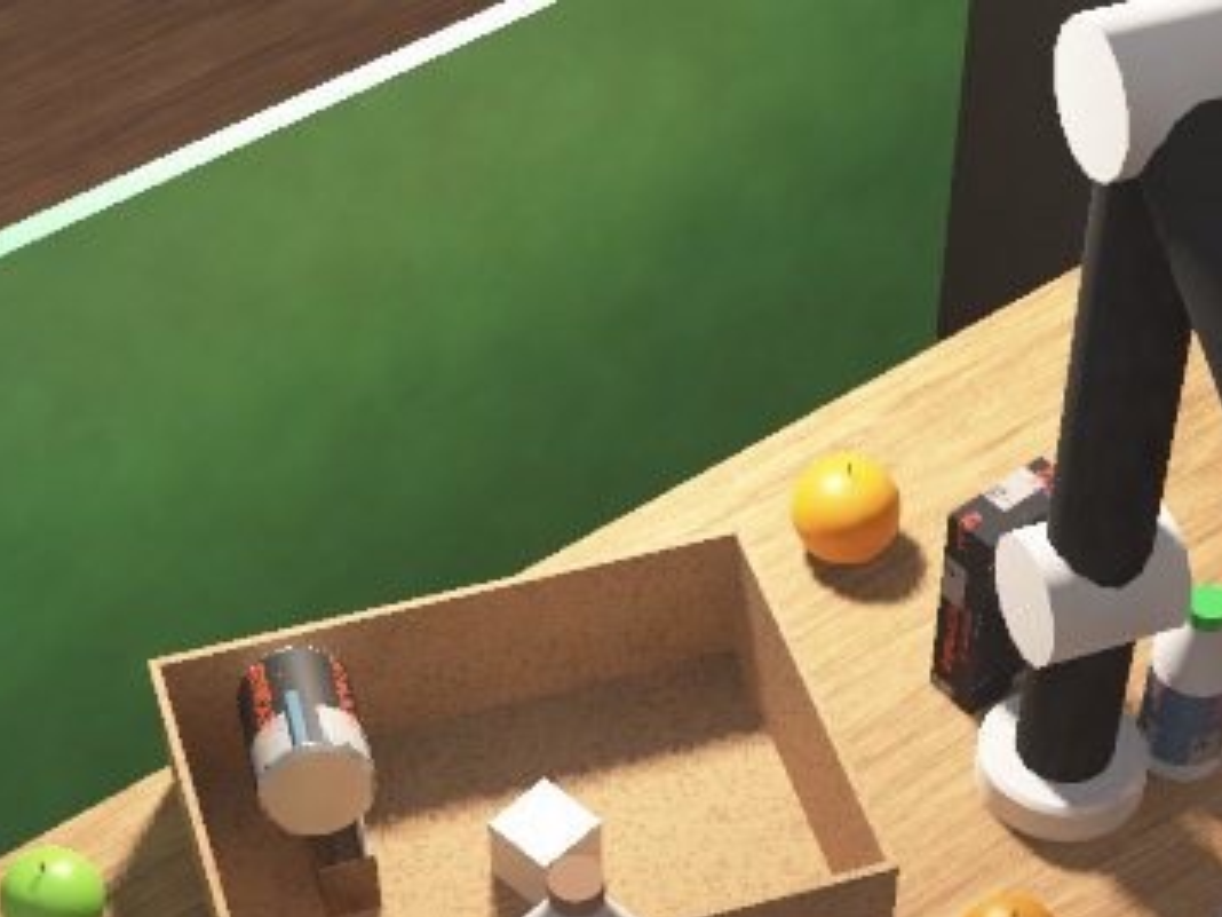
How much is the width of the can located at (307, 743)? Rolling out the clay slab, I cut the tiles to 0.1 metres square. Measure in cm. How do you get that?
Distance from the camera ≈ 178.8 cm
Opposite edges: (251, 755), (360, 727)
Apparent size = √((360 − 251)² + (755 − 727)²) = 113 px
Focal length ≈ 2890 px
True size = distance from the camera × apparent size / focal length = 178.8 × 113 / 2890 = 7.0 cm
